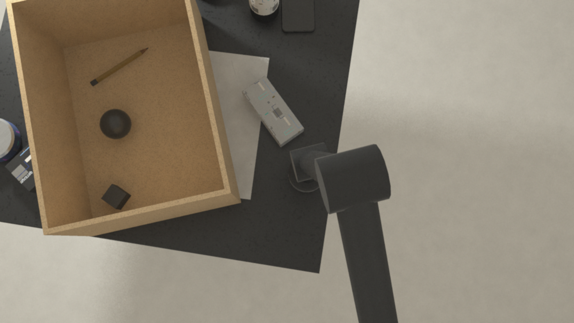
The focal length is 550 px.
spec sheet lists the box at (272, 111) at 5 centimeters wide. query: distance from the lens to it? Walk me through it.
Real size ~ 5.0 cm (your figure)
Edge pixels: (261, 119), (284, 102)
Apparent size = sqrt((284 - 261)**2 + (119 - 102)**2) = 29 px
Distance = focal length * real size / apparent size = 550 * 5.0 / 29 = 94.8 cm
